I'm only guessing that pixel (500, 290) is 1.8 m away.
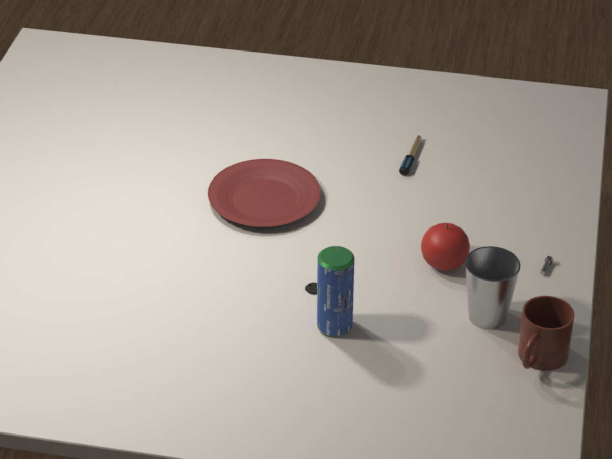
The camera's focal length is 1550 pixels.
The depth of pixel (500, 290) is 2.2 m.
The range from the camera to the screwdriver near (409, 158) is 2.6 m.
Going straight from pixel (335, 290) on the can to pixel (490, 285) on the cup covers 0.2 m.
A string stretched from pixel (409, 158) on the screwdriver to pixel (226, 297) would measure 0.4 m.
